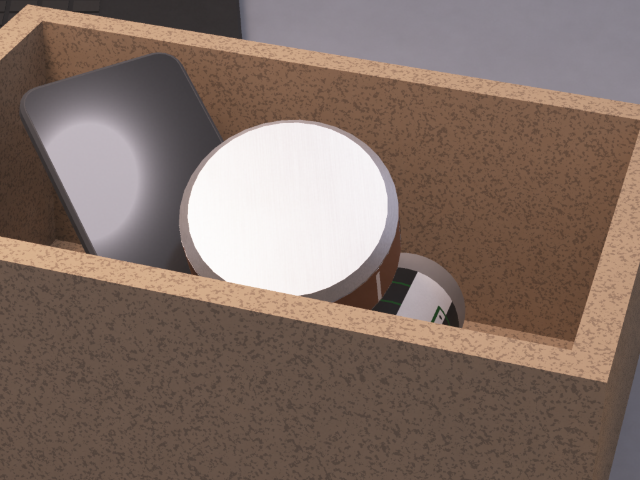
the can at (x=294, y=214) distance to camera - 25.4 in
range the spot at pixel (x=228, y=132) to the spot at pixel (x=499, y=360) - 9.8 in
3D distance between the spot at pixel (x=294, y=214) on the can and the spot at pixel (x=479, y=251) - 5.5 in
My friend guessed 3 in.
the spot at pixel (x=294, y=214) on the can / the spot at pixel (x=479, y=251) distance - 5.5 in
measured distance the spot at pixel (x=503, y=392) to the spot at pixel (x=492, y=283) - 8.1 in
